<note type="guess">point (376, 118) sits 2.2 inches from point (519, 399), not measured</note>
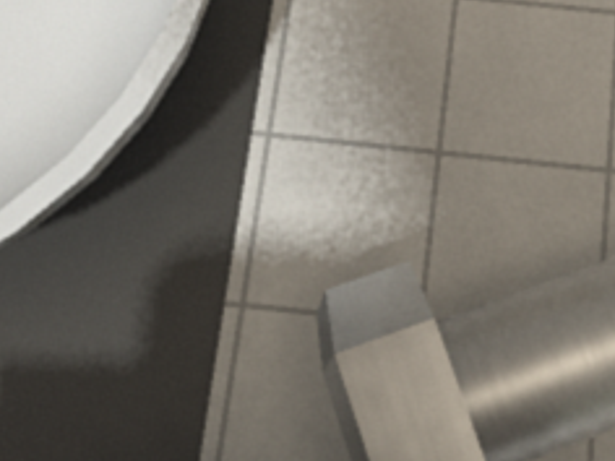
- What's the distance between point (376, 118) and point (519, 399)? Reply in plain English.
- That's roughly 2 inches.
